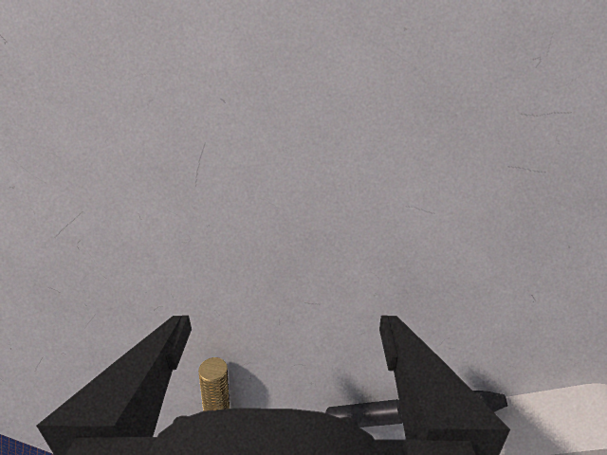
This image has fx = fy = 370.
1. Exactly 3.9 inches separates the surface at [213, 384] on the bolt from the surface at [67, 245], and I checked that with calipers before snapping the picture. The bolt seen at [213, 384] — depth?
7.5 inches
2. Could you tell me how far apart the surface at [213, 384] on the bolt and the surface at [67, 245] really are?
3.9 inches
